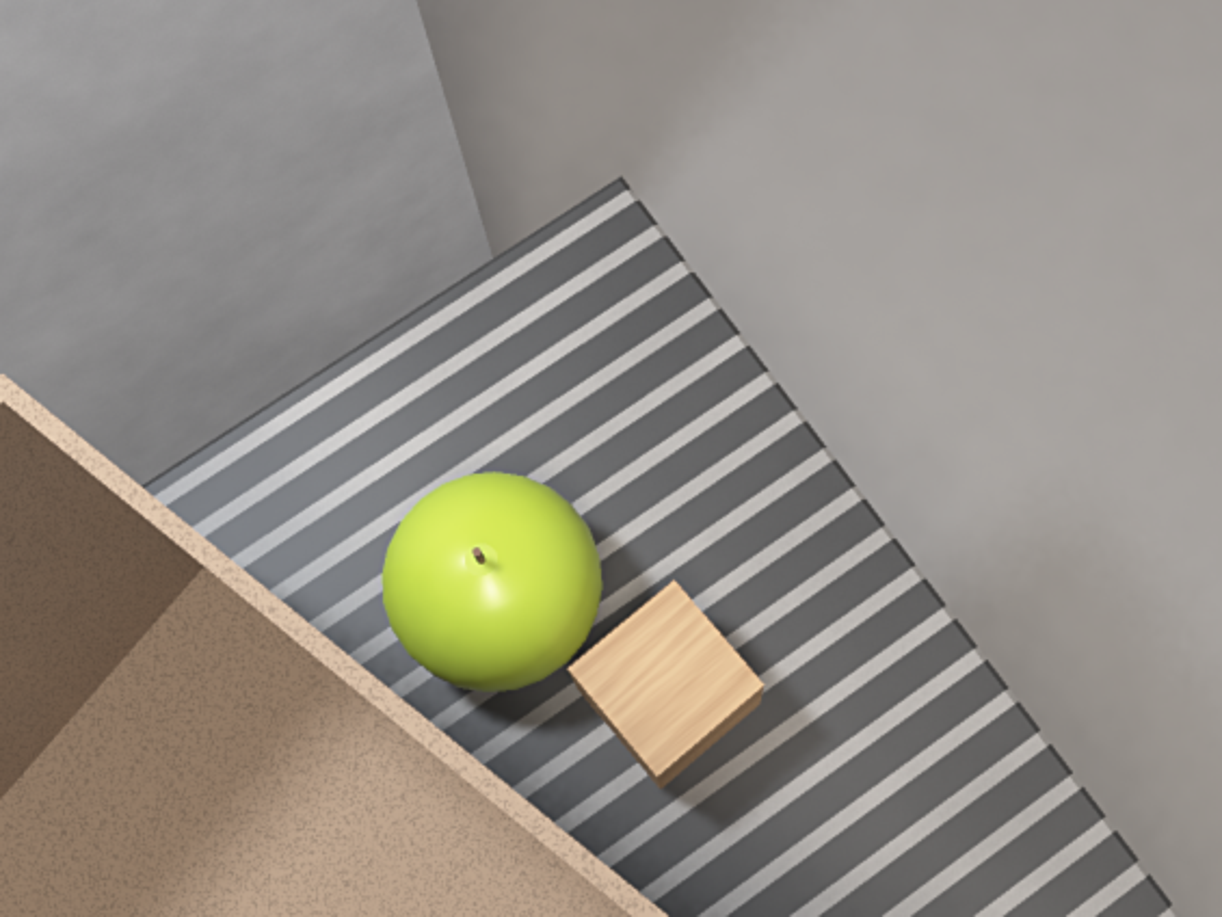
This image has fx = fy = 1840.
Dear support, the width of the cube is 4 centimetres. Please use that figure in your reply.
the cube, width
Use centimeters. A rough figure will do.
4 centimetres
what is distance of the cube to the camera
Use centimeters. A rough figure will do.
Roughly 52 centimetres
